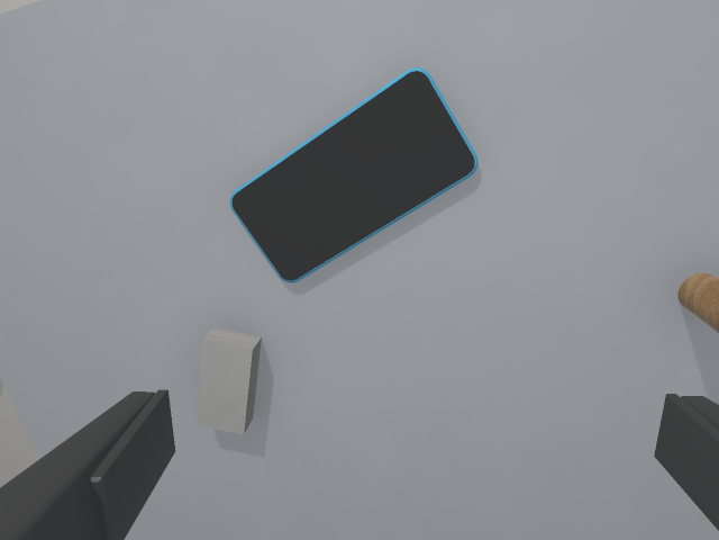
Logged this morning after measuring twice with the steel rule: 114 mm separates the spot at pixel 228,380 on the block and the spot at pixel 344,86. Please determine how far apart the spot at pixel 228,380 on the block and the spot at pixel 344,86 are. It comes to 114 mm.
